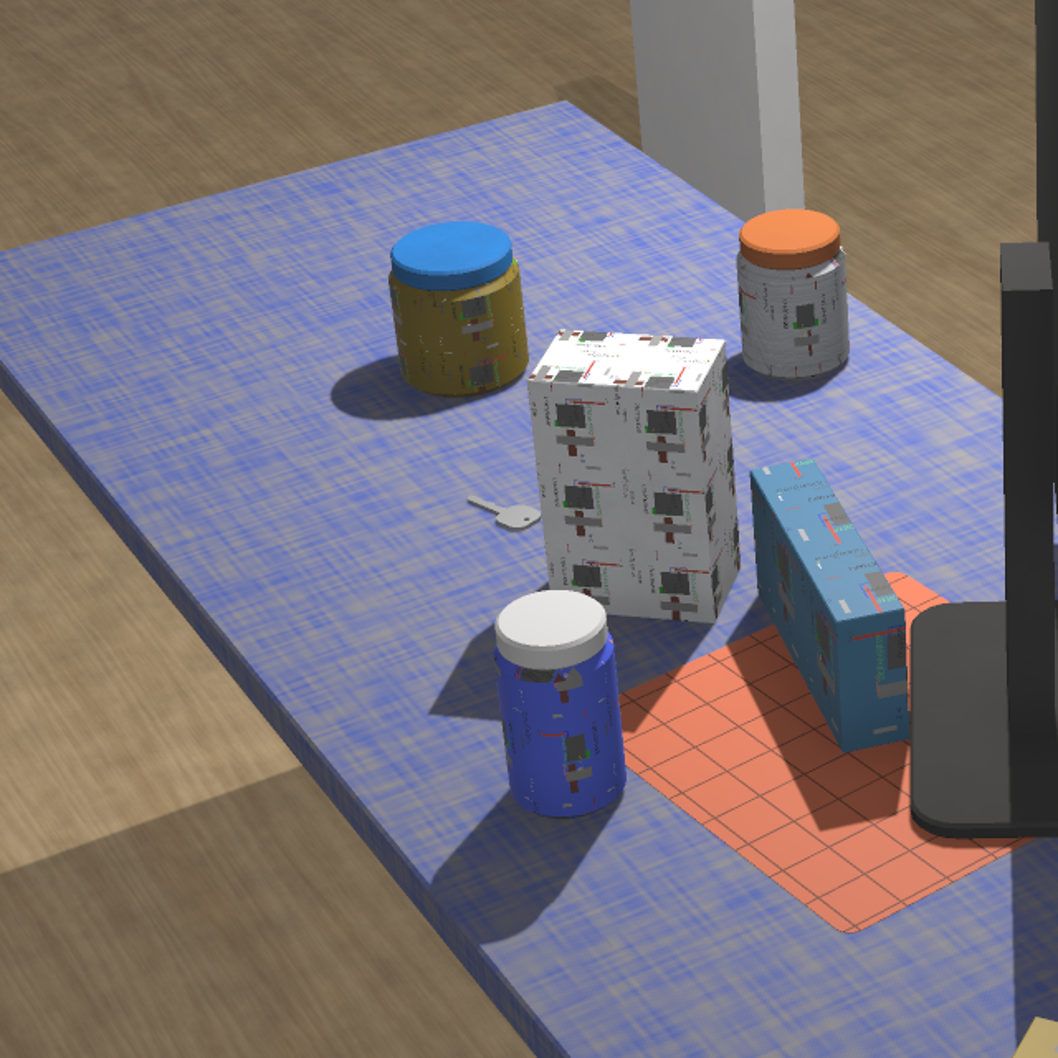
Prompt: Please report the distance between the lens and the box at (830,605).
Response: The z-distance from the camera to the box at (830,605) is 158 centimetres.

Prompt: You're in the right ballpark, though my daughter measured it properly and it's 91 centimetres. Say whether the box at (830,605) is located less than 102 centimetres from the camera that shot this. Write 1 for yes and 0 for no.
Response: 1

